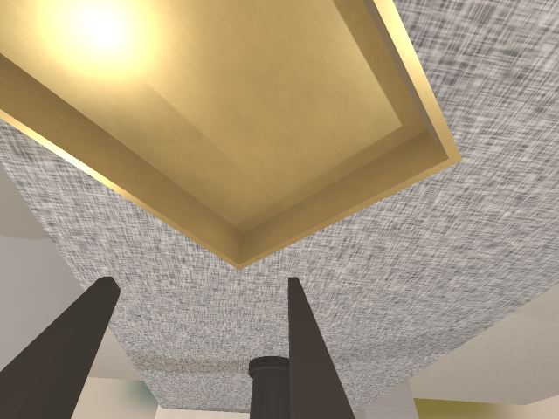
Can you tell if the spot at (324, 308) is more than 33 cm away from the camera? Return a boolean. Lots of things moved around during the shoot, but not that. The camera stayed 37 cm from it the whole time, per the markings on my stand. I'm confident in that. True.
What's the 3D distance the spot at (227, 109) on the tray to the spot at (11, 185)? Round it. Straight line: 72 cm.
